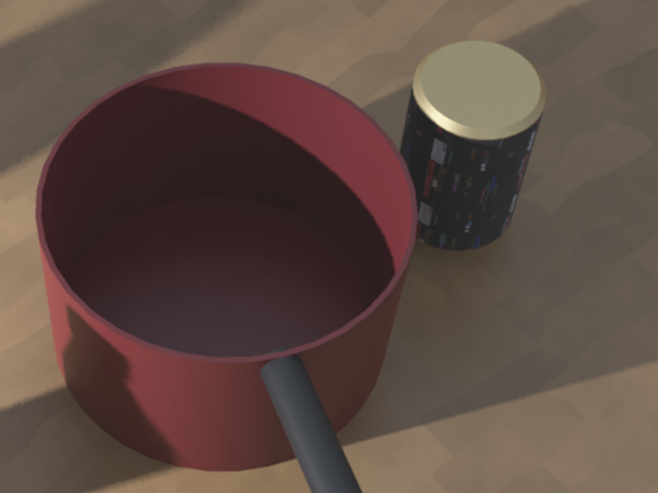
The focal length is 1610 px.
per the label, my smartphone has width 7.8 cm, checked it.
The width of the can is 7.2 cm.
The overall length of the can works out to 12.5 cm.
